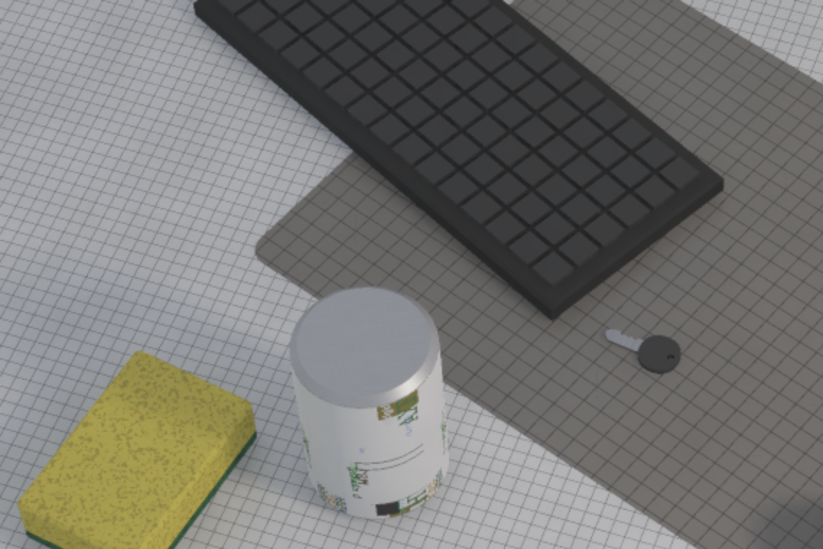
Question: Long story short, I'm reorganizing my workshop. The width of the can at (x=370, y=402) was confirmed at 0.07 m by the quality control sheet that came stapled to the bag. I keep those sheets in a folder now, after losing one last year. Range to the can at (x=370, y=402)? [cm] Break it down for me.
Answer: Physical span = 7.0 cm, as given
Edges: (300, 413), (442, 391)
Span in the image = sqrt((442 - 300)^2 + (413 - 391)^2) = 144 px
Focal length: about 3190 px
Distance = focal length * physical span / span in the image = 3190 * 7.0 / 144 = 155.1 cm
